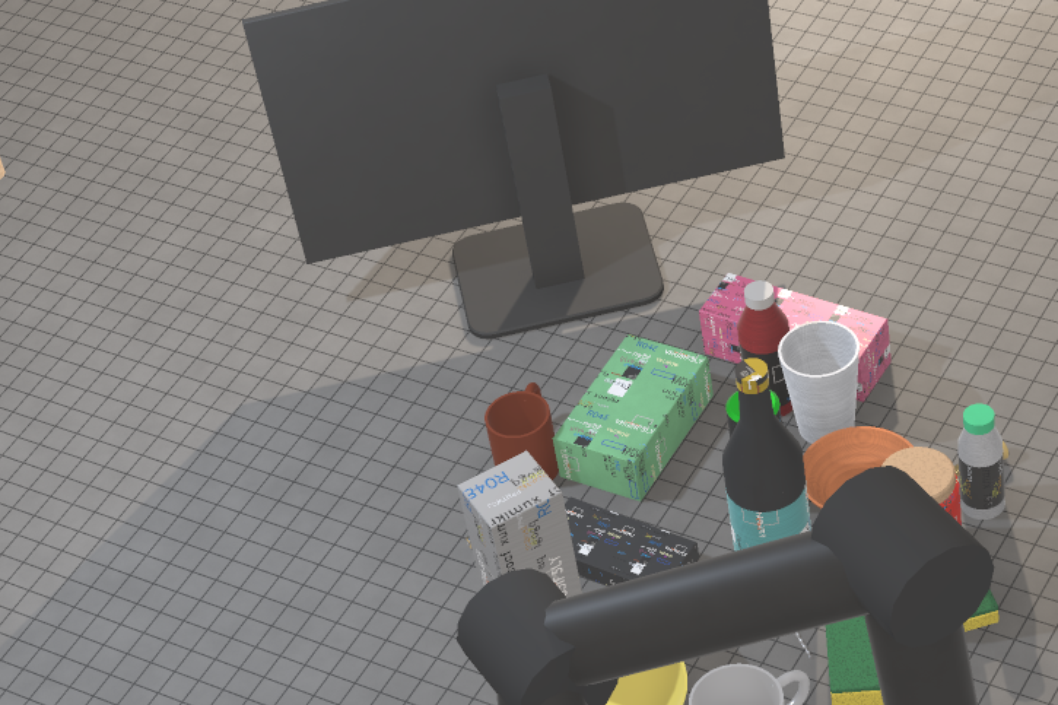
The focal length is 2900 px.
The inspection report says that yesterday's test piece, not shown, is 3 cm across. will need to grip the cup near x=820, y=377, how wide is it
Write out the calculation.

Distance ≈ 291.8 cm
Endpoints: (789, 388), (857, 369)
Apparent size = √((857 - 789)² + (388 - 369)²) = 71 px
True size = distance · apparent size / focal length = 291.8 · 71 / 2900 = 7.1 cm
